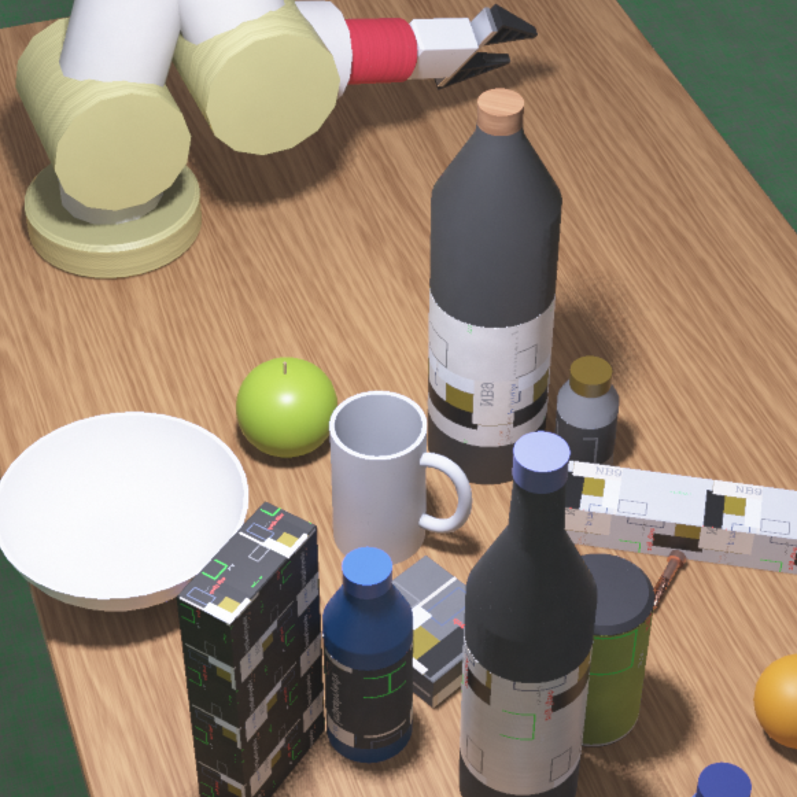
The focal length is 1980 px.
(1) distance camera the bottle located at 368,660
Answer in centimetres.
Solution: 119.9 centimeters
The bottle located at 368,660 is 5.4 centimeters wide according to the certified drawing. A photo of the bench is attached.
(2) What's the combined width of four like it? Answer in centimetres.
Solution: 21.6 centimeters
